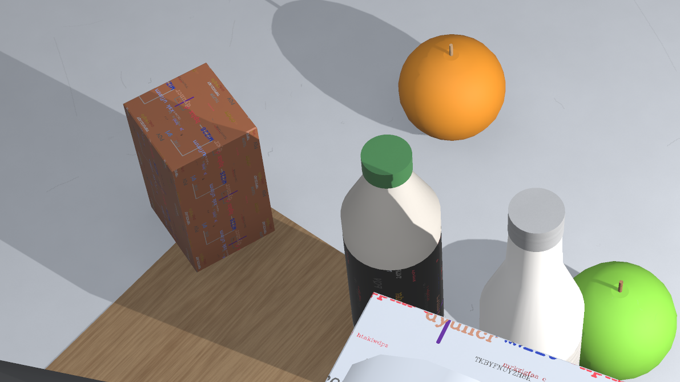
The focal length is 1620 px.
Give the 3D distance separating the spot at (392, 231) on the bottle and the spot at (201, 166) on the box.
I get 6 inches.
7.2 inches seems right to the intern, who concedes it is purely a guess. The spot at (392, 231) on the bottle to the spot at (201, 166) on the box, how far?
About 6 inches apart.
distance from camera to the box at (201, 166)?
The camera is 41.1 inches from the box at (201, 166).
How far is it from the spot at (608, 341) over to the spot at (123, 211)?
I'd say 14.4 inches.
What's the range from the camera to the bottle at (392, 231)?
Estimated at 37.8 inches.
